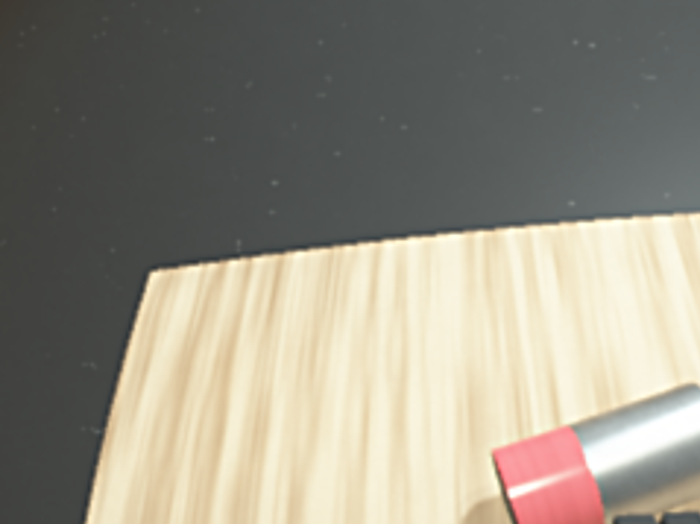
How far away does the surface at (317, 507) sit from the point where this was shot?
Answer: About 7.9 inches.
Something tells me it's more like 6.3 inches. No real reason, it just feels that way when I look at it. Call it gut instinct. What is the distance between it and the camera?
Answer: About 7.9 inches.
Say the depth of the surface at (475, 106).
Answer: About 12.6 inches.
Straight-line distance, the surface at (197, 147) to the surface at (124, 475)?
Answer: About 7.3 inches.
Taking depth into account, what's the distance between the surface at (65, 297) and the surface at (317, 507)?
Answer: About 6.8 inches.
